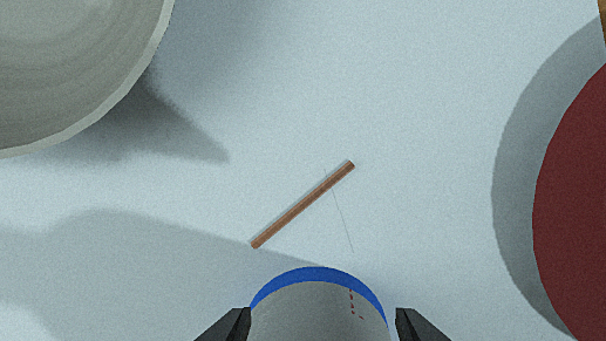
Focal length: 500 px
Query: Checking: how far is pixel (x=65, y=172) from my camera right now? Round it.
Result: 21 cm
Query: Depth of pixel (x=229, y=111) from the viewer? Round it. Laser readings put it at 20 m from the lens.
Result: That 20 m doesn't fit this picture. I'd estimate 20 cm.
